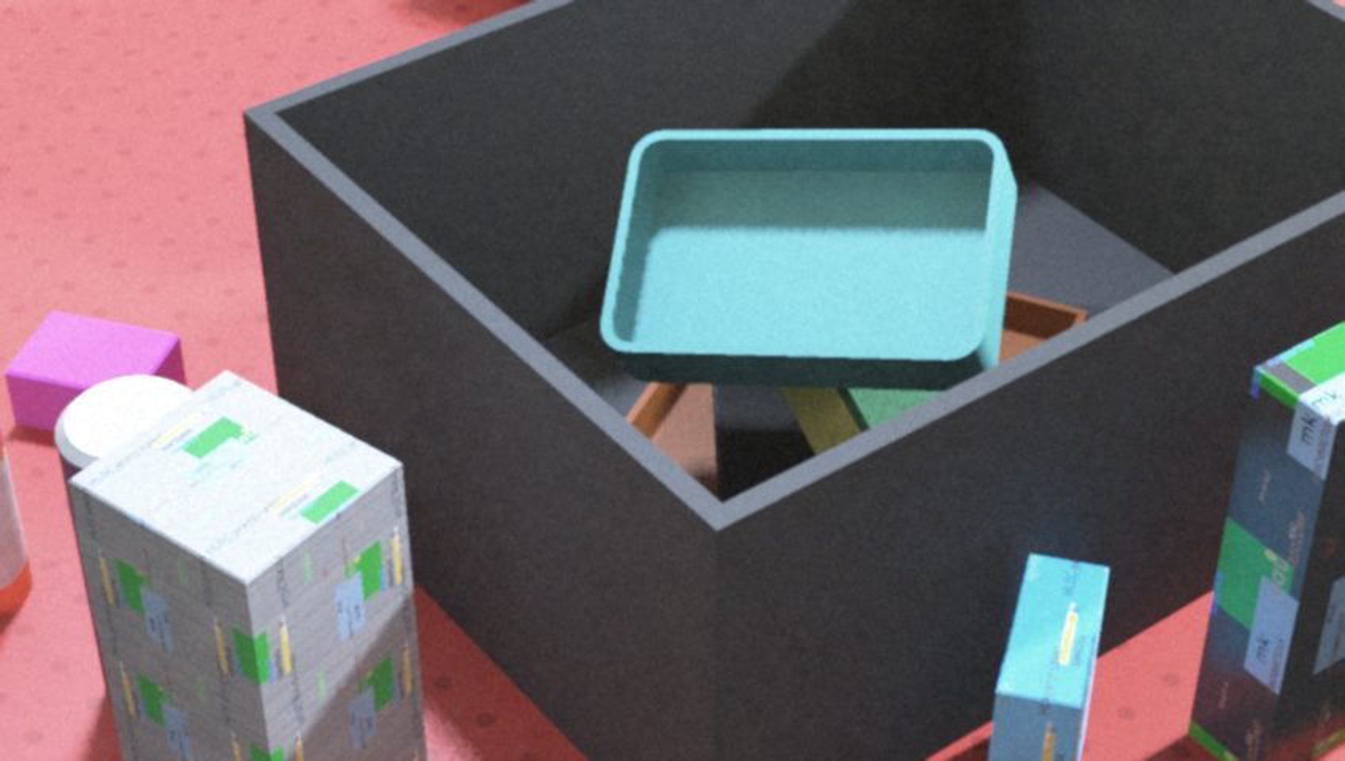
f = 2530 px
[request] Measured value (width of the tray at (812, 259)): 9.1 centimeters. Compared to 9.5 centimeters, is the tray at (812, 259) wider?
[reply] No
